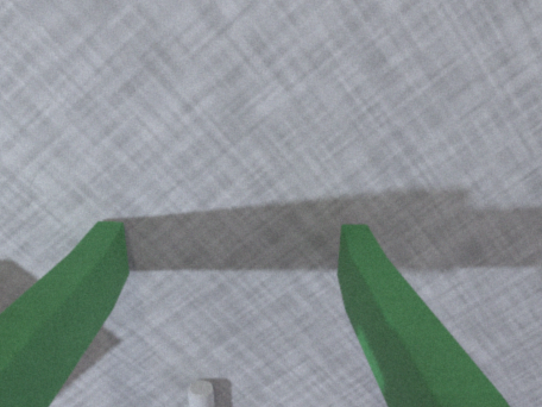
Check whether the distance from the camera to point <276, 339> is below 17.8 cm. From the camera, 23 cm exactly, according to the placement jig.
Nope
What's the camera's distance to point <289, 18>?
The depth is 17.5 cm.
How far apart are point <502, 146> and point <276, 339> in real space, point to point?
I get 12 cm.
